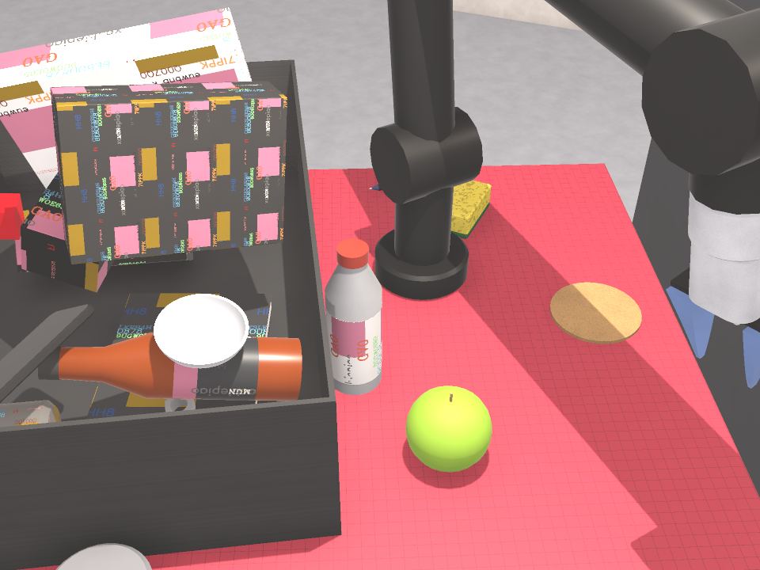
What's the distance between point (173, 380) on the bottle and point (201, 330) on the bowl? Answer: 2 inches
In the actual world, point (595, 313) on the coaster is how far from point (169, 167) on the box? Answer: 19.6 inches
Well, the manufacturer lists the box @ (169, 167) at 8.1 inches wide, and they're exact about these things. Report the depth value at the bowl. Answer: 31.4 inches
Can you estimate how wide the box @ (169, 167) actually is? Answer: 8.1 inches
